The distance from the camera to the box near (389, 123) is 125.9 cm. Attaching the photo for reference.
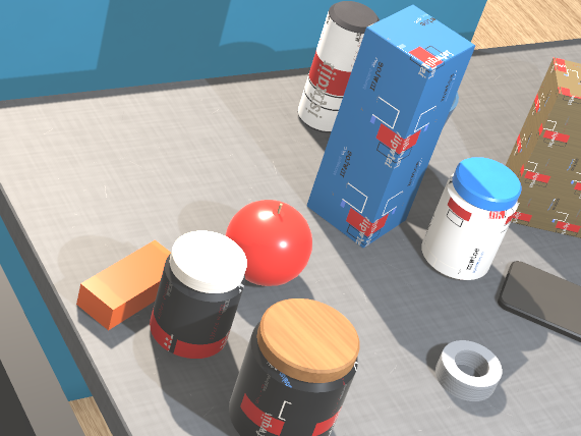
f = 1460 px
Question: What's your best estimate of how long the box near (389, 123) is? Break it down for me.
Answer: Depth ~ 125.9 cm, as given
Edges: (343, 233), (429, 15)
Apparent size = sqrt((429 - 343)**2 + (233 - 15)**2) = 234 px
True size = depth * apparent size / focal length = 125.9 * 234 / 1460 = 20.2 cm
